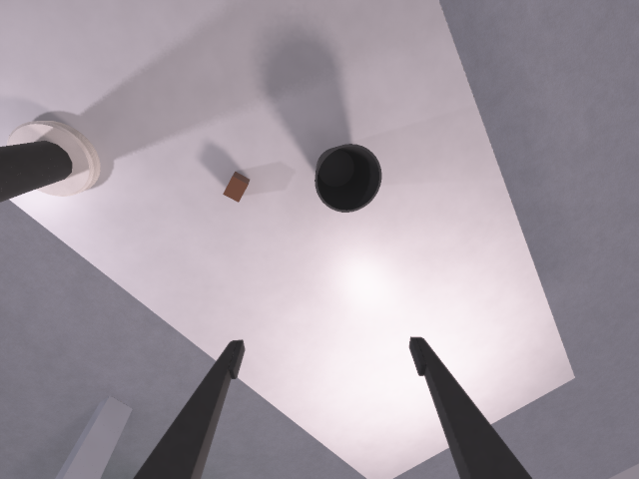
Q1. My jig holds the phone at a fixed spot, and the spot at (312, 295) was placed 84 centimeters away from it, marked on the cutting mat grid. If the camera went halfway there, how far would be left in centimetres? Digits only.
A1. 42

